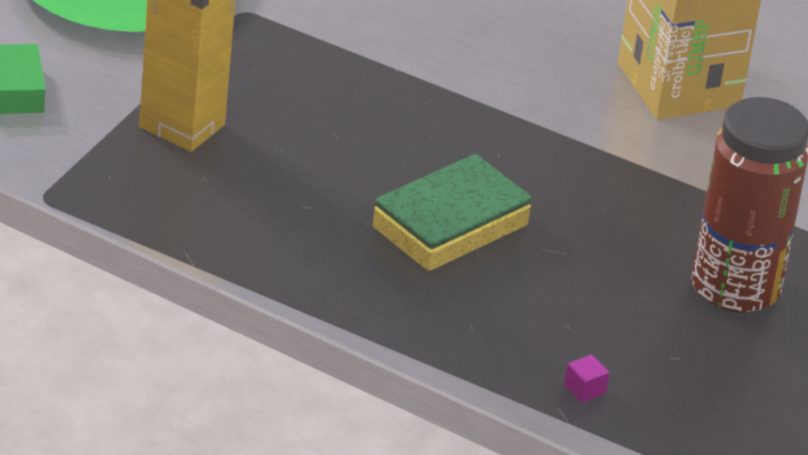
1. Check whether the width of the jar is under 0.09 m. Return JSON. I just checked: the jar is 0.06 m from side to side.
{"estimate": true}
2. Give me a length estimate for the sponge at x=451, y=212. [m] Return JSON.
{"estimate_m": 0.1}
